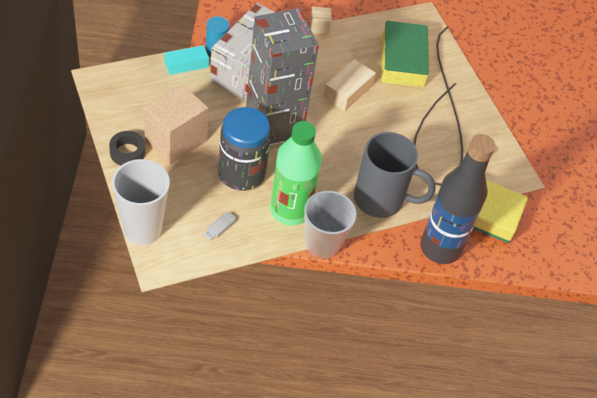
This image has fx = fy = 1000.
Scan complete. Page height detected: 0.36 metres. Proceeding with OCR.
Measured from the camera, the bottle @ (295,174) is 1.29 metres away.
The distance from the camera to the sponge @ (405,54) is 1.56 metres.
